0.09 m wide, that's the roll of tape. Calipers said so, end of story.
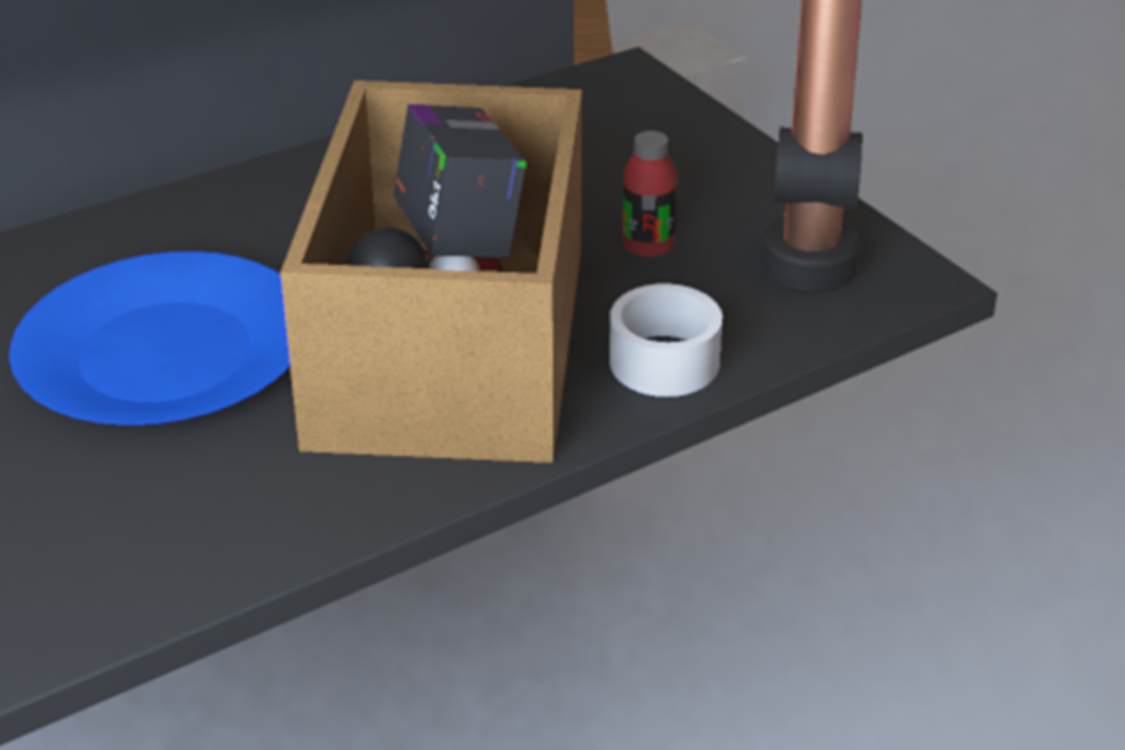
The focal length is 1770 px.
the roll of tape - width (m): 0.09
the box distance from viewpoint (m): 1.39
